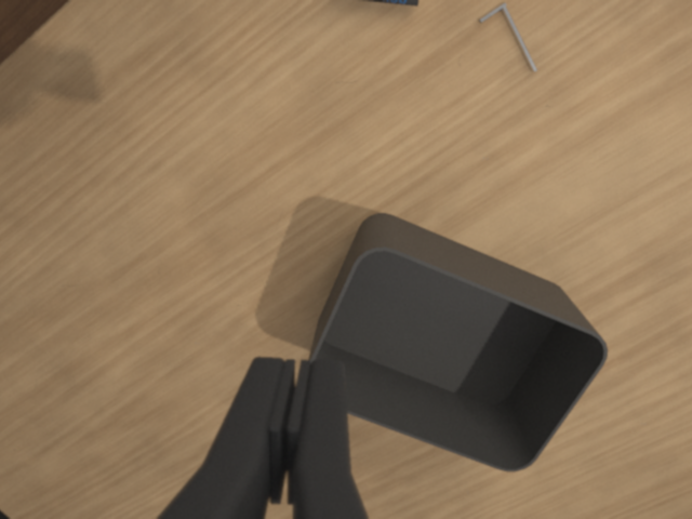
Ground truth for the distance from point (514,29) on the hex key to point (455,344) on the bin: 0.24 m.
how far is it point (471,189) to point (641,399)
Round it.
0.24 m.
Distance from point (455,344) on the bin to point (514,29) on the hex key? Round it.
0.24 m.
